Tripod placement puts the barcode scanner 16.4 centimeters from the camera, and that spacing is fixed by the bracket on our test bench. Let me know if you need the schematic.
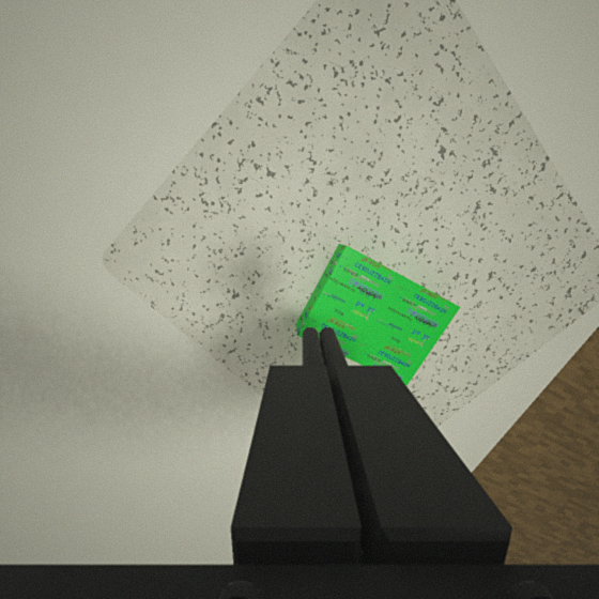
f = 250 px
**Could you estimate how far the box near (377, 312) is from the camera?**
20.8 centimeters.

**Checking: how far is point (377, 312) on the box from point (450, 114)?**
17 centimeters.

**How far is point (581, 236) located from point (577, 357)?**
141.8 centimeters.

